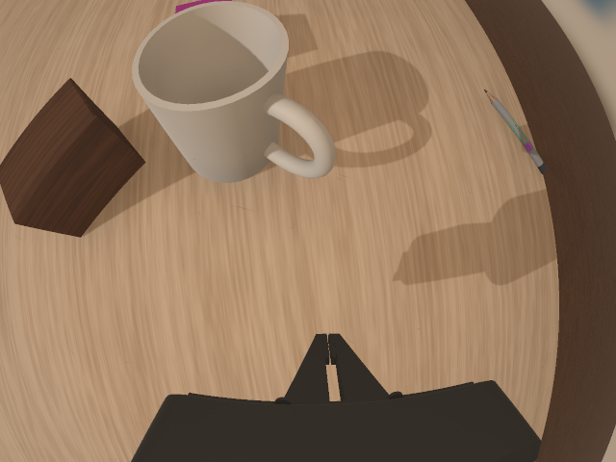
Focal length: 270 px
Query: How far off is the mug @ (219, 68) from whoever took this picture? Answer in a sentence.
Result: I'd estimate 13.9 cm.
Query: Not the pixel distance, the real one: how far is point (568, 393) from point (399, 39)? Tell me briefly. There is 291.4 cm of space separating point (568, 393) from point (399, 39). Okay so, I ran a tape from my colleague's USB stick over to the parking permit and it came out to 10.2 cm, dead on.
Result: 291.4 cm
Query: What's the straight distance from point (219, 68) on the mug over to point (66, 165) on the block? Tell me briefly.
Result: 10.9 cm
